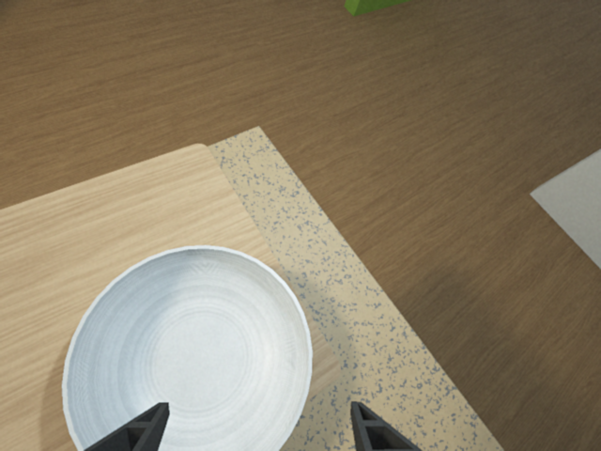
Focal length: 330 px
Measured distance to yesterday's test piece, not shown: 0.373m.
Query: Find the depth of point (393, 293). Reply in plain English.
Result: The distance between the lens and point (393, 293) is 1.325m.
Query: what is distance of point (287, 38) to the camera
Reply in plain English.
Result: The range from the camera to point (287, 38) is 1.813m.
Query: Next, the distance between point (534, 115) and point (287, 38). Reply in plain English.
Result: The distance from point (534, 115) to point (287, 38) is 1.537m.
